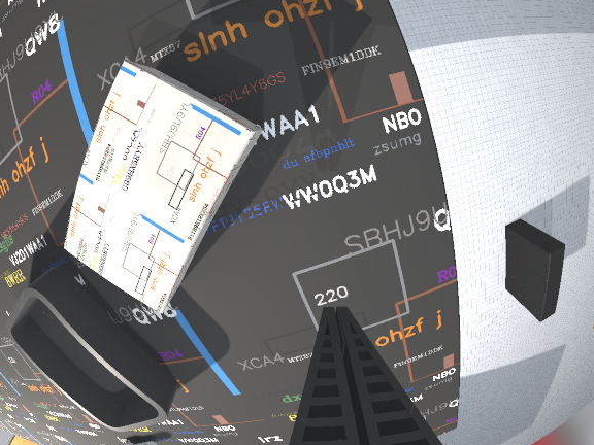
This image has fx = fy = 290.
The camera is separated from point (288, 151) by 15cm.
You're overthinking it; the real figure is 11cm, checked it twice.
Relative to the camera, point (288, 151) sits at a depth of 11cm.
